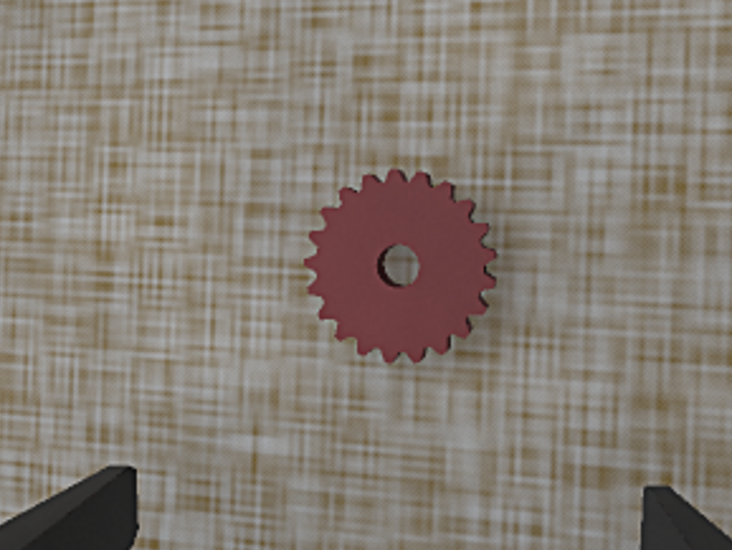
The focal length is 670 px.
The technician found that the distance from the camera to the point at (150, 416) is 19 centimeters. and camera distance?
19 centimeters

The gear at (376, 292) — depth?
16.3 centimeters

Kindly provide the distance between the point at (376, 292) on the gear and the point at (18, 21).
12.7 centimeters

